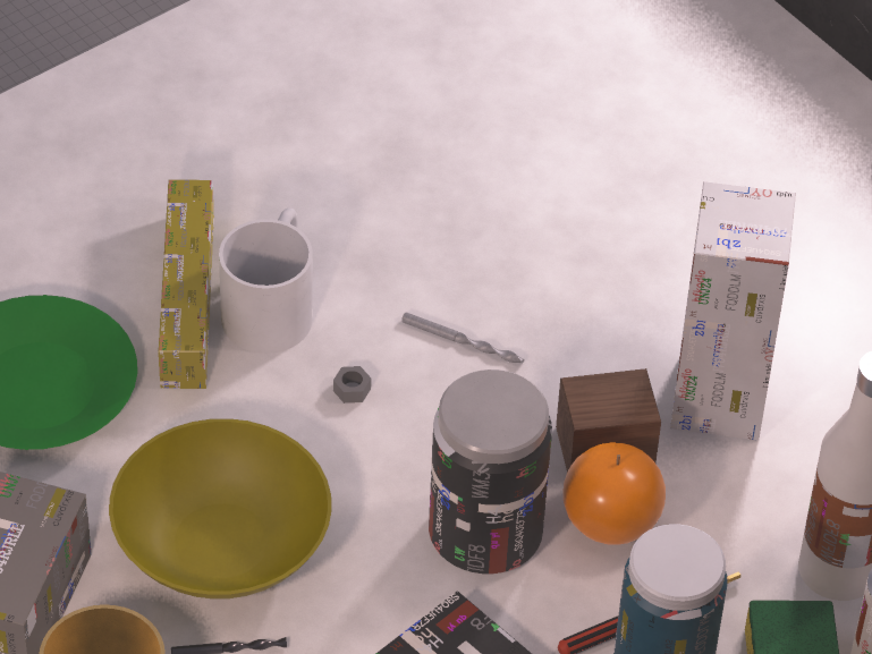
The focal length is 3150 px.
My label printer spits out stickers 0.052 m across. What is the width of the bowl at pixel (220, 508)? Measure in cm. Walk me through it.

Depth ≈ 233.0 cm
Opposite edges: (150, 576), (289, 437)
Apparent size = sqrt((289 - 150)^2 + (576 - 437)^2) = 197 px
Actual size = depth * apparent size / focal length = 233.0 * 197 / 3150 = 14.6 cm
